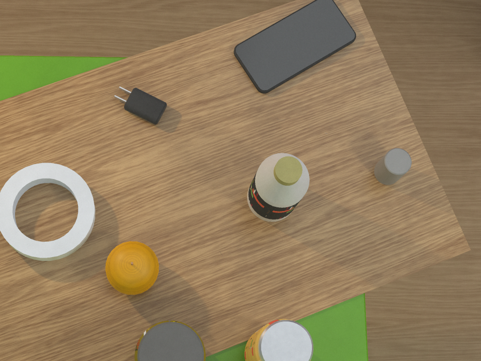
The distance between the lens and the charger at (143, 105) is 119.3cm.
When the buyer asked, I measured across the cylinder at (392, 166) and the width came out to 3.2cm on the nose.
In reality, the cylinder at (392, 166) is 3.2cm wide.
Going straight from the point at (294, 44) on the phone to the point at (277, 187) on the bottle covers 24.4cm.
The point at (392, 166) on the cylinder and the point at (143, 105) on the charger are 31.2cm apart.
